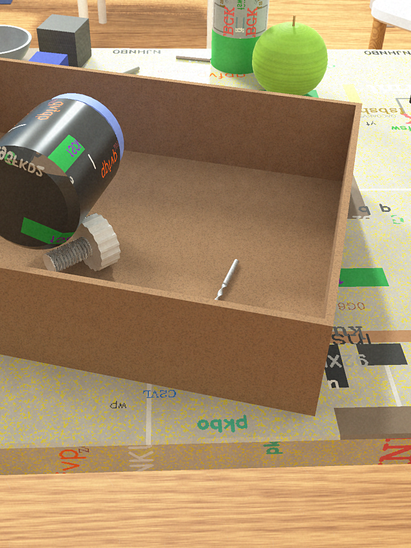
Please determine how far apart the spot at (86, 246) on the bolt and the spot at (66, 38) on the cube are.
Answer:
My estimate is 34.6 cm.
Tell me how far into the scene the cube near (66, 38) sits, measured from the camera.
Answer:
Somewhere near 74.1 cm.
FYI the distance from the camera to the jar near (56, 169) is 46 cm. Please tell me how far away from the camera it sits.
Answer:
The stated value is 46 cm.
